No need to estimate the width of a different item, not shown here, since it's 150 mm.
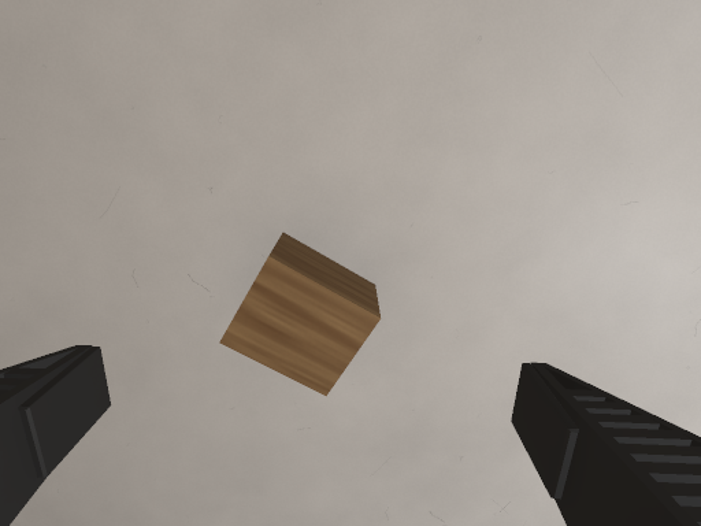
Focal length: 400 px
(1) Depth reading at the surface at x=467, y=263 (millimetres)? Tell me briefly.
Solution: It's roughly 156 mm from the lens.
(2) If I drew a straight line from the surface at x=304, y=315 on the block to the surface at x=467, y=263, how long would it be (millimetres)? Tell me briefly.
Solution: The distance is about 67 mm.
